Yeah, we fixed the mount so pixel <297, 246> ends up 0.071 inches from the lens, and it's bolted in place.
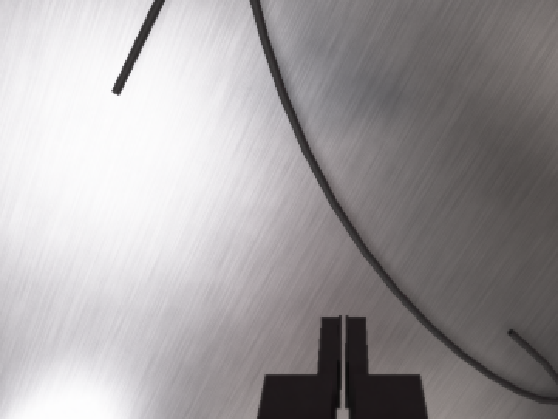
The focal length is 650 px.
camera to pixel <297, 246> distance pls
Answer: About 11.2 inches, going by the photo. Is 0.071 inches a typo?
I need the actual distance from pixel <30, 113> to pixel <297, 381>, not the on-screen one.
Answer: 7 inches
